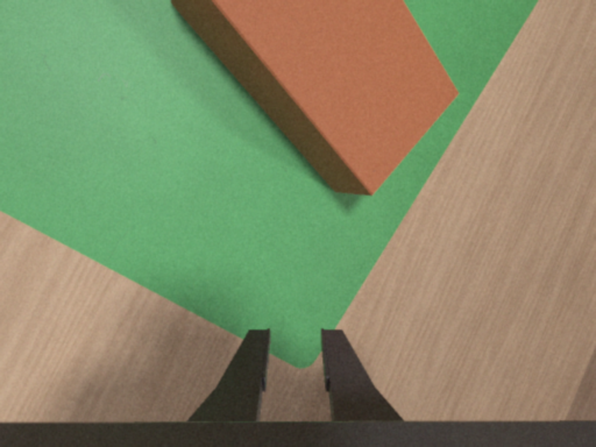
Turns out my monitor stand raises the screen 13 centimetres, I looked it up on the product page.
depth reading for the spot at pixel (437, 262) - 26 centimetres.
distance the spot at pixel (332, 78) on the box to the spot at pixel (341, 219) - 9 centimetres.
